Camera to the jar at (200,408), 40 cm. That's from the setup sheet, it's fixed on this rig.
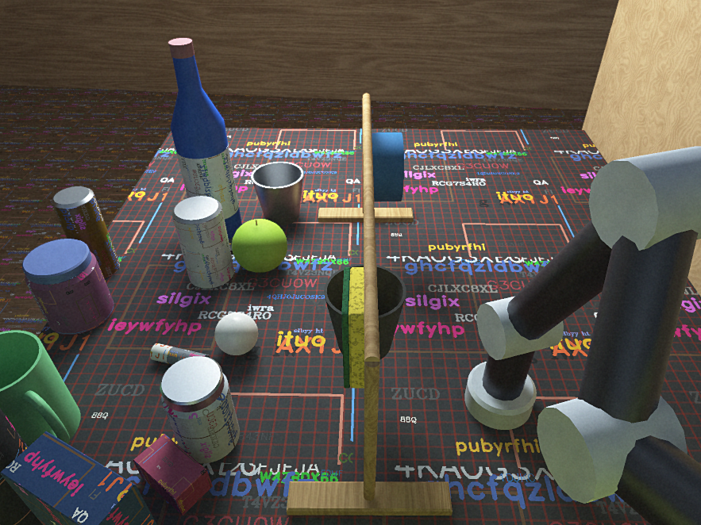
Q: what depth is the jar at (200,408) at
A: 40 cm
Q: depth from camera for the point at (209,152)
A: 60.7 cm
